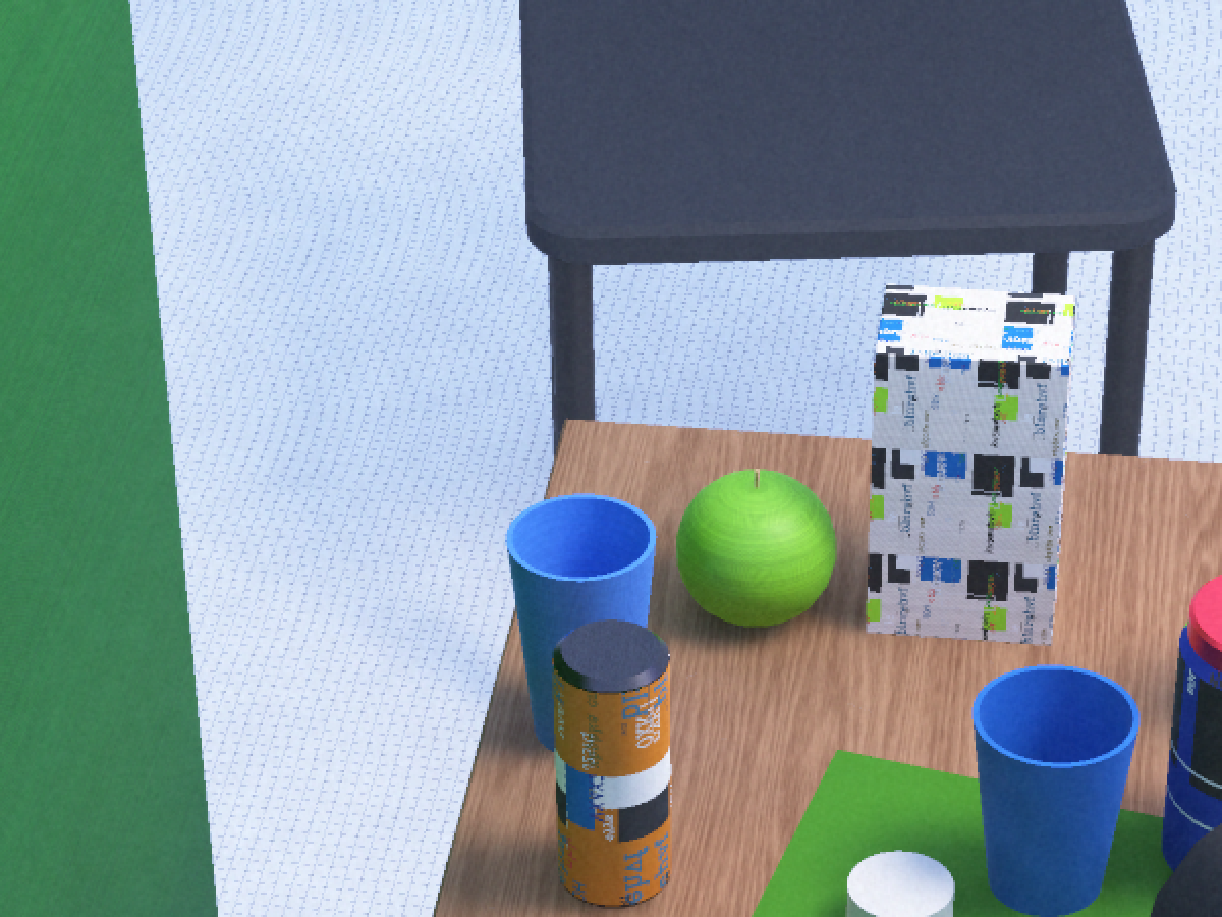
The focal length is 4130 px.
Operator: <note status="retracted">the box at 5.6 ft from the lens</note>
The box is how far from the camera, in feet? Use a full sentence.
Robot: The range from the camera to the box is 6.6 ft.
